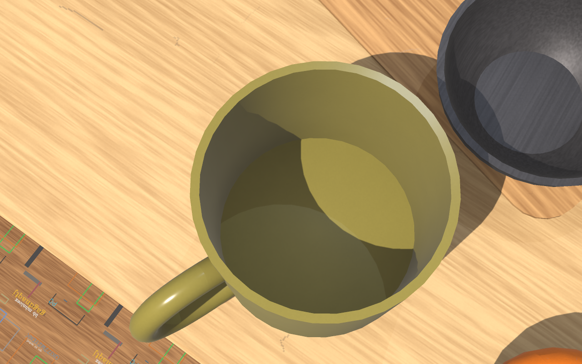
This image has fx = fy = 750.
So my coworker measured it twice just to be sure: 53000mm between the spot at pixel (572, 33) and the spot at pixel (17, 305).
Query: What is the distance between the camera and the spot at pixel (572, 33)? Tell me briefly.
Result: Depth: 322mm.
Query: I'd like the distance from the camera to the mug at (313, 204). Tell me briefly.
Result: 314mm.
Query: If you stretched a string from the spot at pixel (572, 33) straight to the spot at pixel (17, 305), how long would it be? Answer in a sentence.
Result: I think there's been a mix-up: it looks like 1084mm, not 53000mm.
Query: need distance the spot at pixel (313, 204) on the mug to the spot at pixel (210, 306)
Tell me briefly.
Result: Roughly 62mm.
